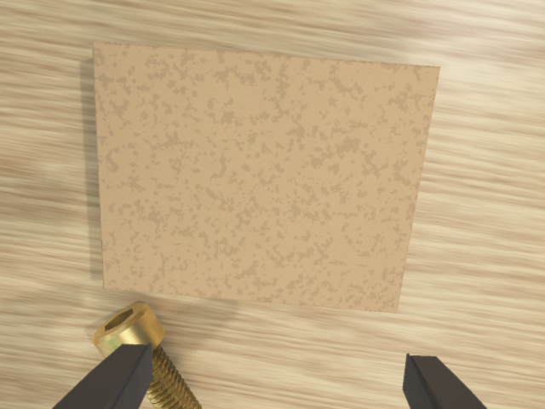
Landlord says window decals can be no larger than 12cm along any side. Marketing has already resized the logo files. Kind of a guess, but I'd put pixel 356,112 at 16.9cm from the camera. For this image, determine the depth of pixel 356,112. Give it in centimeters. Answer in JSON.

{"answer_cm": 15.6}

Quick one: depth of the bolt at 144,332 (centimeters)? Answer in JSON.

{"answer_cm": 19.4}

